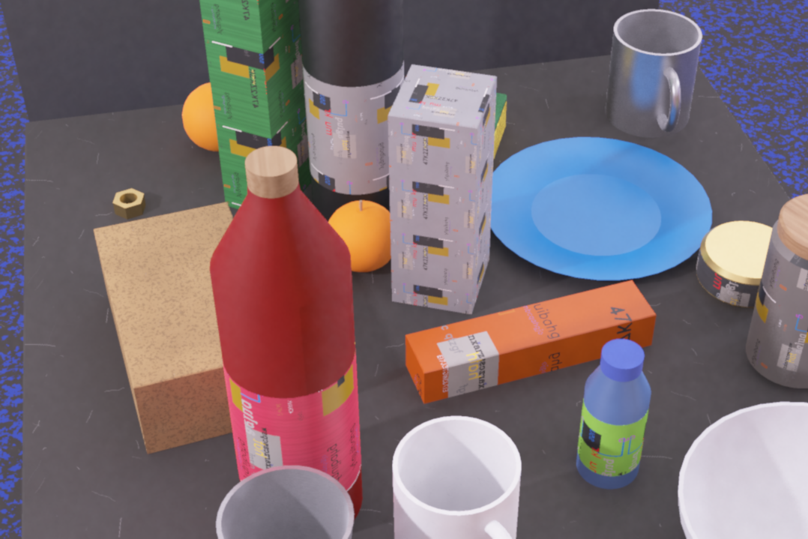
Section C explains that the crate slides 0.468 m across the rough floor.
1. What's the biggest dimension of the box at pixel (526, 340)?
Somewhere around 0.208 m.
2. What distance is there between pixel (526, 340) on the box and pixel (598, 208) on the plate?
roughly 0.228 m
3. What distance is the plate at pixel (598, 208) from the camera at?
Estimated at 1.239 m.
